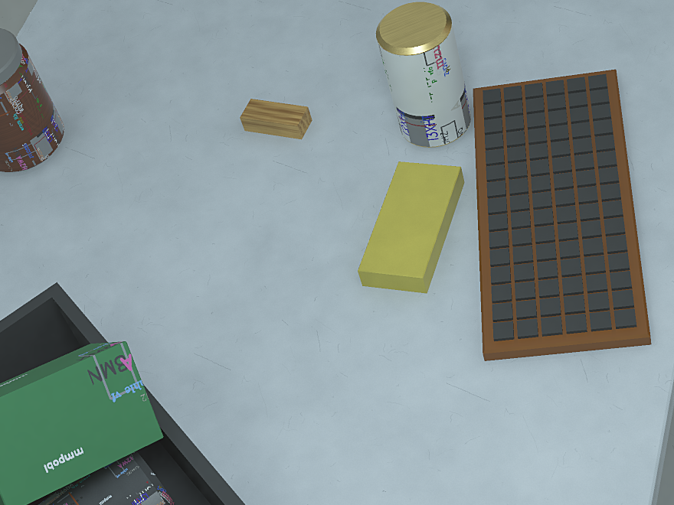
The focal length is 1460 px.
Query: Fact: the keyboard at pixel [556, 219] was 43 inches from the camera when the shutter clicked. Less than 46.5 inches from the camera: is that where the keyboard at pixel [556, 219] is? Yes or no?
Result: yes
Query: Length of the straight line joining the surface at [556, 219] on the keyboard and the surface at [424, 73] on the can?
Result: roughly 5.9 inches
